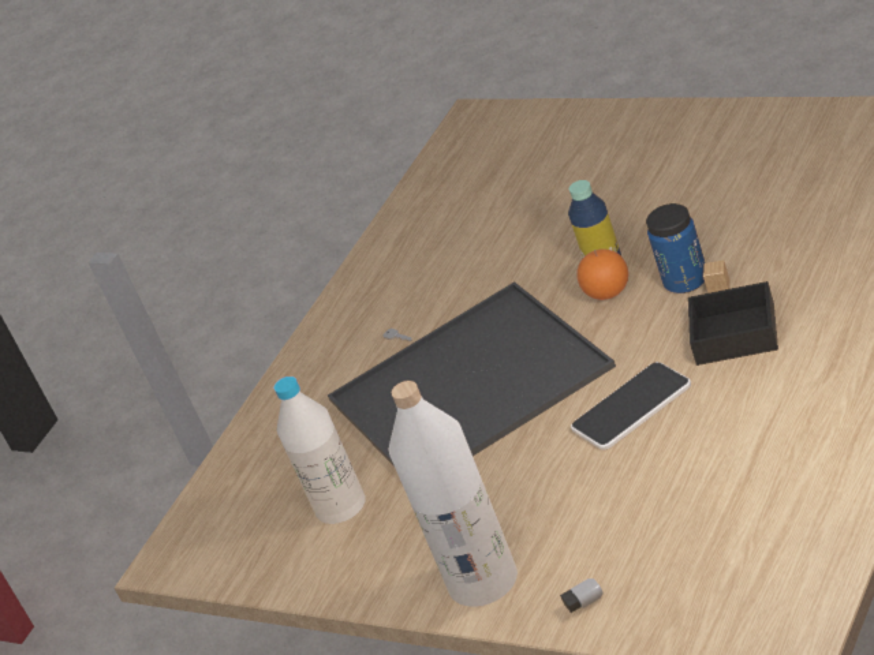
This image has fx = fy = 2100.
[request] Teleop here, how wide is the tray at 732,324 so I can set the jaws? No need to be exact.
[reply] I'd estimate 12 cm.
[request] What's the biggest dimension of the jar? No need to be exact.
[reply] 12 cm.
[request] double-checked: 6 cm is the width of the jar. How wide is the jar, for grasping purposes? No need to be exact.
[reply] The answer is 6 cm.
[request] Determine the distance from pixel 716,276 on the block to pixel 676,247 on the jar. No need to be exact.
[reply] Straight line: 7 cm.
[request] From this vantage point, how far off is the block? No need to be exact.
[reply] The camera is 281 cm from the block.
